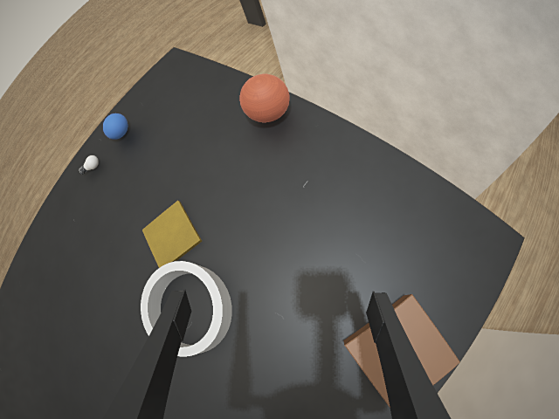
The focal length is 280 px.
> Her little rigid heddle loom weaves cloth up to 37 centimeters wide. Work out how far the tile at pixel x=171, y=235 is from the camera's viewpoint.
29.8 centimeters.
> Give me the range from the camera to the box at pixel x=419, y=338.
19.1 centimeters.
